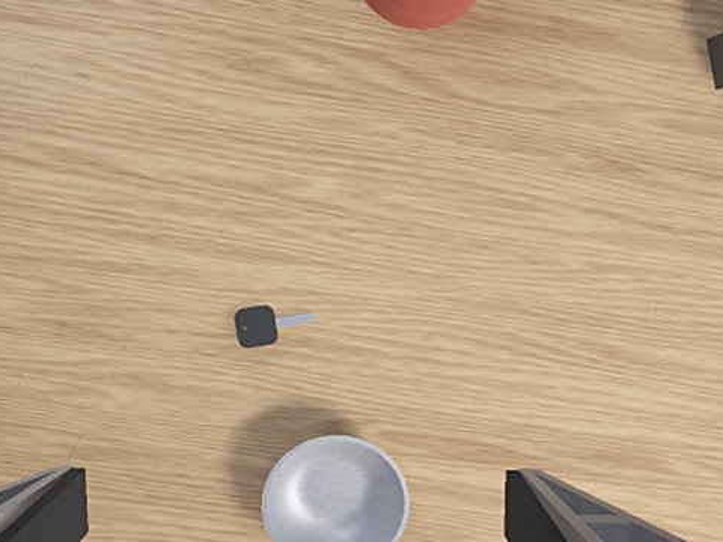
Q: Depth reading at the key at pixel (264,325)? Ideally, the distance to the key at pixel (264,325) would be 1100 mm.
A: 357 mm.
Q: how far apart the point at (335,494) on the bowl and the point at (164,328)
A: 165 mm.
